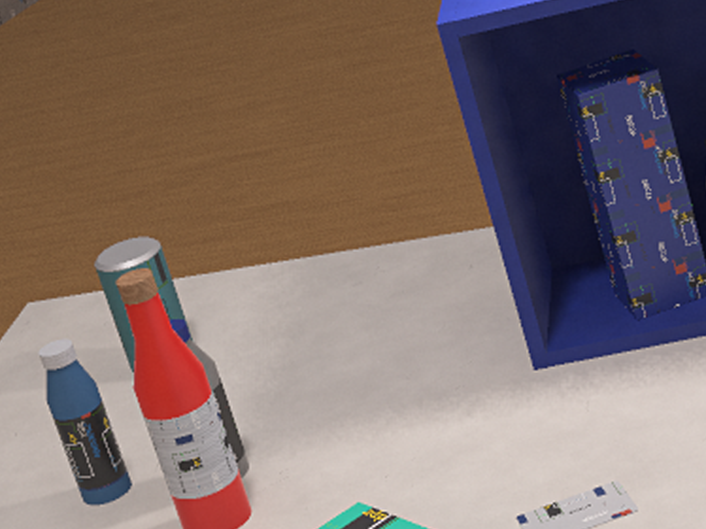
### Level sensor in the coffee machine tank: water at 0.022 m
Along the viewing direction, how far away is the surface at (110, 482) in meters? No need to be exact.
The surface at (110, 482) sits about 2.1 m away.

